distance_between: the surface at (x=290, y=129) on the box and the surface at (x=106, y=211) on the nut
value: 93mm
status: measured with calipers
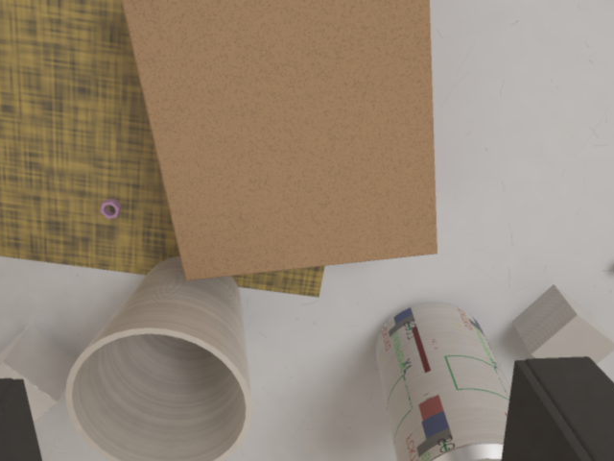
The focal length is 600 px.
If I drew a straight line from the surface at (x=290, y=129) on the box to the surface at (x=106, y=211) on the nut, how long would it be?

93mm

